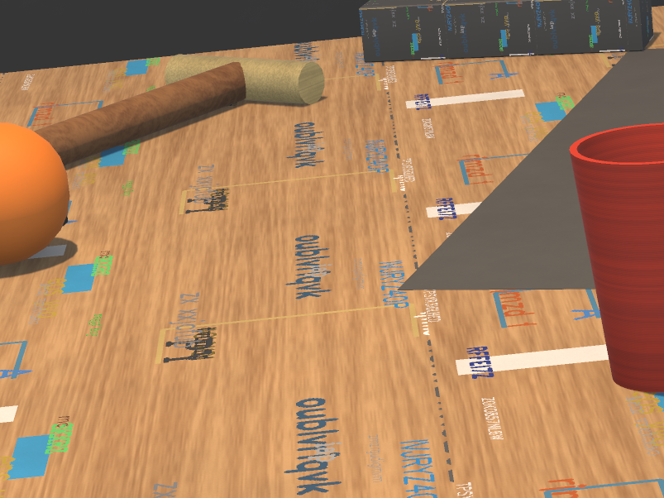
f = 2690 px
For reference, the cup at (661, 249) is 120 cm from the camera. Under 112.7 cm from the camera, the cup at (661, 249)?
no
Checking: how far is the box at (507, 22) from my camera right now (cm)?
197.4
